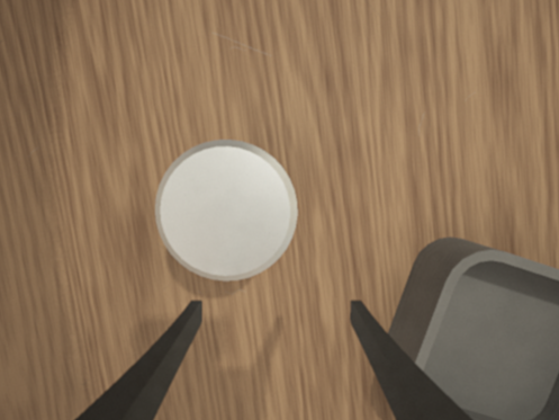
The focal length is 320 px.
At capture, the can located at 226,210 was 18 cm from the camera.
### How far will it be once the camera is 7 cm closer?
11 cm.

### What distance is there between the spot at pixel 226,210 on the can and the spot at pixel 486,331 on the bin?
About 29.4 cm.

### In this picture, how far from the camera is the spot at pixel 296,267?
About 30.9 cm.

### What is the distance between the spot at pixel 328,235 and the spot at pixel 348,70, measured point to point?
About 15.3 cm.

